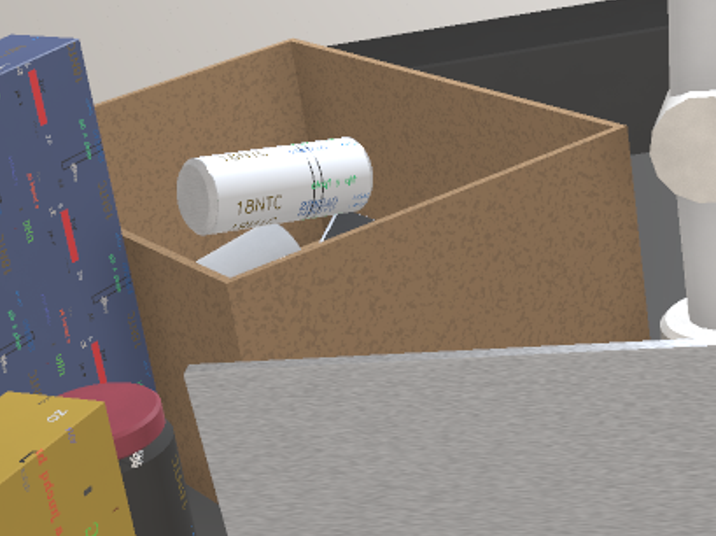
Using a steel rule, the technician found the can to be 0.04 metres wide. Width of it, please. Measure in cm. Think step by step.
Real size = 4.0 cm (given)
There's nothing to calculate: the width is 4.0 cm.
